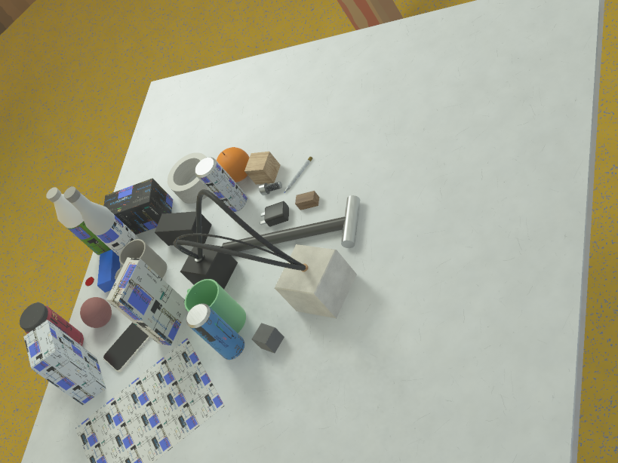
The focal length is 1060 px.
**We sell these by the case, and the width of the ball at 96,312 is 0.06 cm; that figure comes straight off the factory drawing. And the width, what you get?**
It looks closer to 0.06 metres, so I'd double-check that 0.06 cm.

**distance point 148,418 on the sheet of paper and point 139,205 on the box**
0.5 metres

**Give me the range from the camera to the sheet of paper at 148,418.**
2.09 metres

